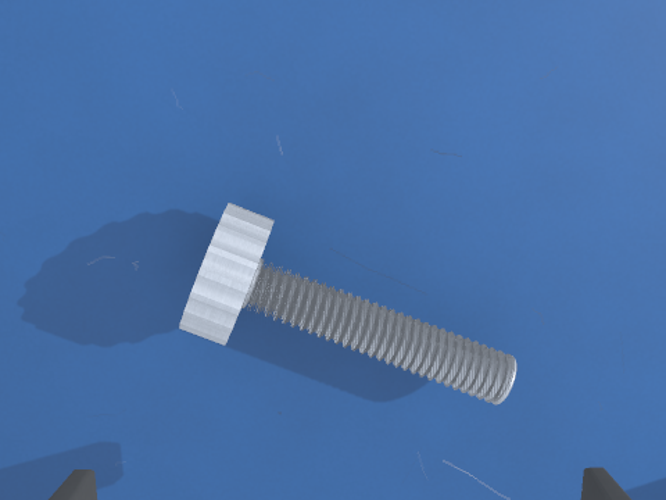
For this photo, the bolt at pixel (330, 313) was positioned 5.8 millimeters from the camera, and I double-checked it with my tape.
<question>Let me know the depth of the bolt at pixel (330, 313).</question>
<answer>I think there's been a mix-up: it looks like 141 millimeters, not 5.8 millimeters.</answer>
